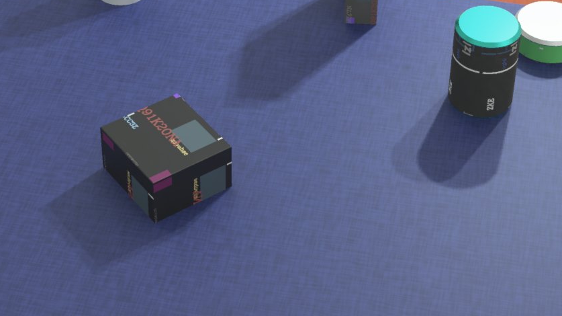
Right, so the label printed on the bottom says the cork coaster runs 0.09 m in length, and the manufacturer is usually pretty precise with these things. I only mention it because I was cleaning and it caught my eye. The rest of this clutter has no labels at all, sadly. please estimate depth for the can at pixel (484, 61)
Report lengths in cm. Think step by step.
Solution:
True size: about 12.6 cm
Edge pixels: (477, 117), (490, 6)
Size in pixels = sqrt((490 - 477)^2 + (117 - 6)^2) = 112 px
Focal length: about 1640 px
Depth = focal length * true size / size in pixels = 1640 * 12.6 / 112 = 184.5 cm
